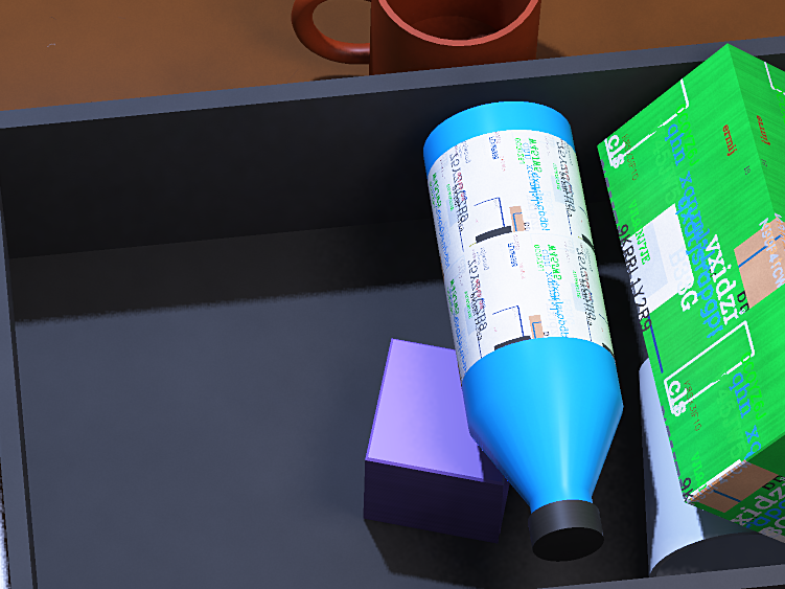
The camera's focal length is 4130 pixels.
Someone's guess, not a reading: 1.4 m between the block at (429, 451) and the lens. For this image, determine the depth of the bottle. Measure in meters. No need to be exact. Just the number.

1.7

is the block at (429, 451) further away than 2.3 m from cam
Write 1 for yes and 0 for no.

0

